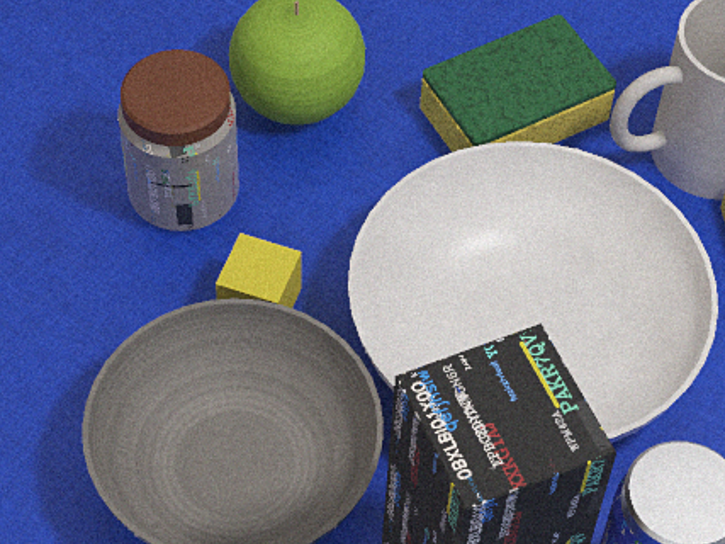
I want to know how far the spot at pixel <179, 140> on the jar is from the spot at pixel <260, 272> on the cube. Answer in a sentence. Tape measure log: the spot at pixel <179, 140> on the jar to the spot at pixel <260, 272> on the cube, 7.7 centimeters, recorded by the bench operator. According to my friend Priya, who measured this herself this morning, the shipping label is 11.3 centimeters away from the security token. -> The spot at pixel <179, 140> on the jar and the spot at pixel <260, 272> on the cube are 7.7 centimeters apart.
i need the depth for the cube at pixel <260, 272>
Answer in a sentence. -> Along the camera's viewing axis, the cube at pixel <260, 272> is 89.7 centimeters out.
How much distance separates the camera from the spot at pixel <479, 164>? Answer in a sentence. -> The range from the camera to the spot at pixel <479, 164> is 93.3 centimeters.
